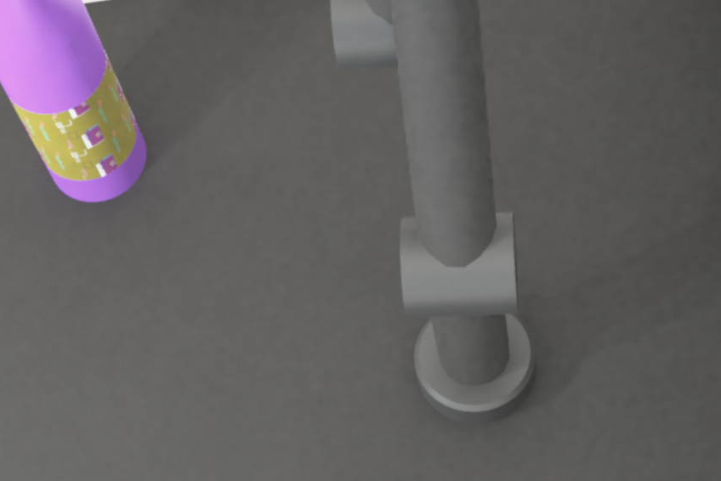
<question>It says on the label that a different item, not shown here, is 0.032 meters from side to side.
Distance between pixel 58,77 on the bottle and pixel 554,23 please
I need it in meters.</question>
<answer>about 0.47 meters</answer>
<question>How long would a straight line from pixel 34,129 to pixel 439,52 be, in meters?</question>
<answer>about 0.48 meters</answer>
